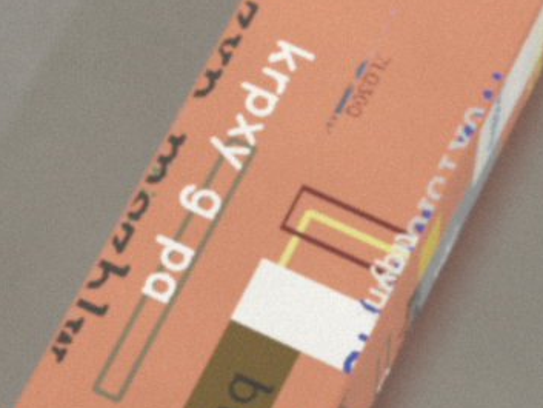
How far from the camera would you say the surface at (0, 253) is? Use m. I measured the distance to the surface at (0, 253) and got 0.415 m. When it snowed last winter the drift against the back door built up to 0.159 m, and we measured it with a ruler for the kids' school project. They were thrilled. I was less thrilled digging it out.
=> 0.415 m
